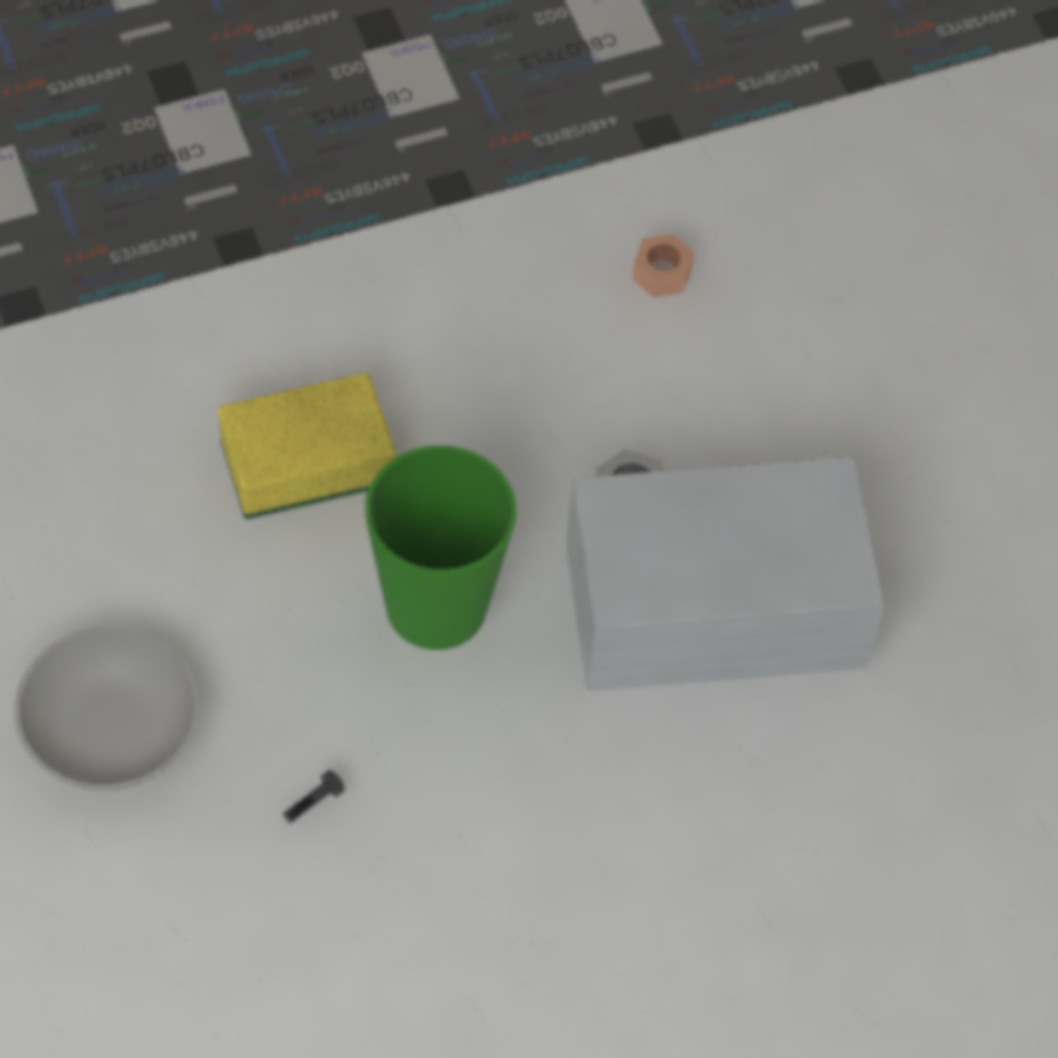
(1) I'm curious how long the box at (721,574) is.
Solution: 0.16 metres
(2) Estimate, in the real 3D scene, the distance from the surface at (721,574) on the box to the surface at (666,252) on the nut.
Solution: 0.27 metres
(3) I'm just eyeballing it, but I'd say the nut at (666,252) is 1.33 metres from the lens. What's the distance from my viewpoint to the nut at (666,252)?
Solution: 1.91 metres
